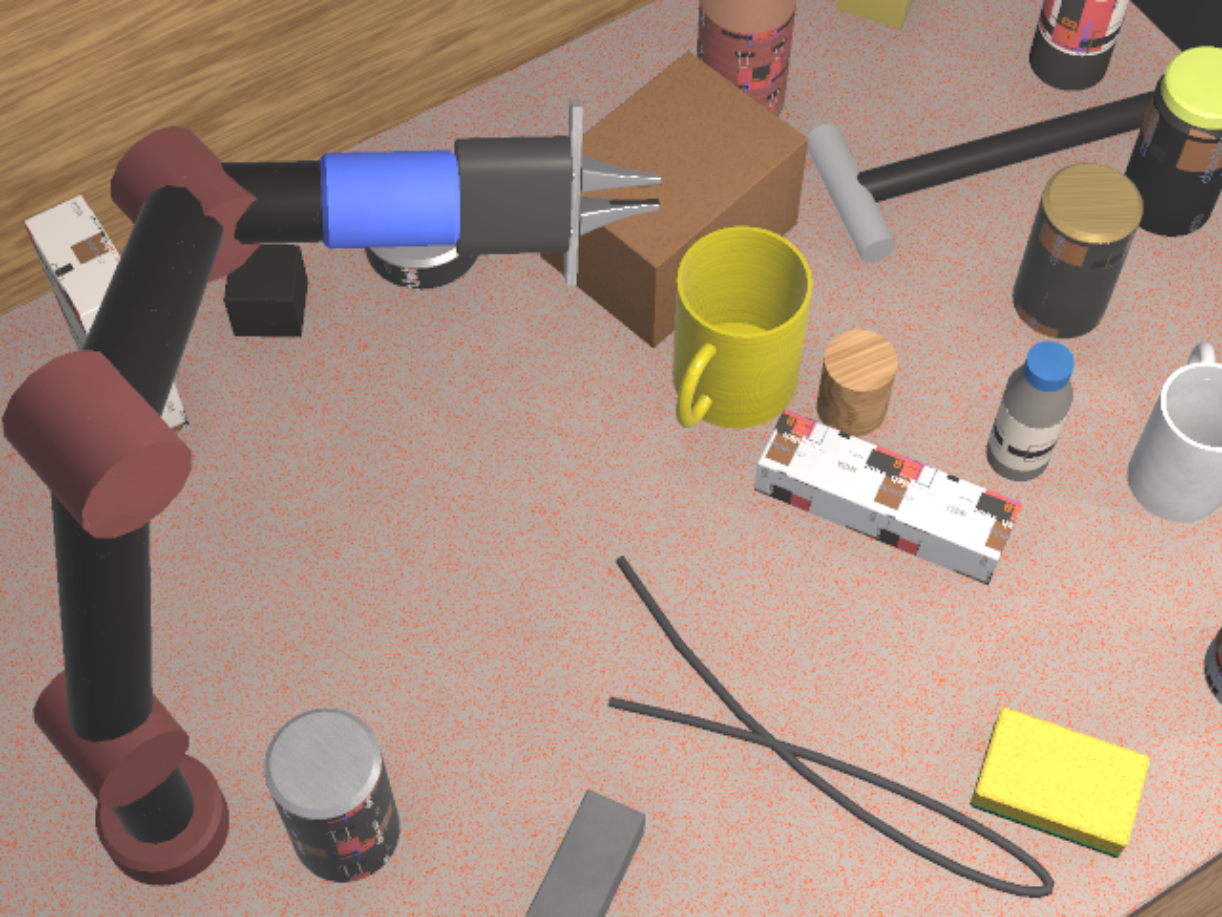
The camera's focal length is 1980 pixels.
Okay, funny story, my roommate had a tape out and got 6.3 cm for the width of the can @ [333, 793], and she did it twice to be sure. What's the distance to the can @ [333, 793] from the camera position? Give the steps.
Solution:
True size = 6.3 cm (your figure)
Edge pixels: (280, 810), (388, 779)
Size in the image = √((388 - 280)² + (810 - 779)²) = 112 px
Distance = focal length · true size / size in the image = 1980 · 6.3 / 112 = 111.4 cm
